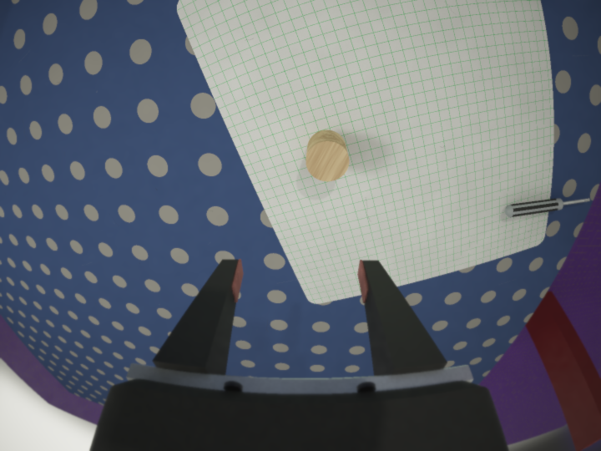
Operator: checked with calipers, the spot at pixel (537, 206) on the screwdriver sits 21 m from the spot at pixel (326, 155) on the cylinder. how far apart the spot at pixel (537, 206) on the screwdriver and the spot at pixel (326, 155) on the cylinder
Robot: 21 m can't be right. It looks like about 21.1cm.
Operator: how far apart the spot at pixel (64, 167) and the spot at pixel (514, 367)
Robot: Close to 248cm.
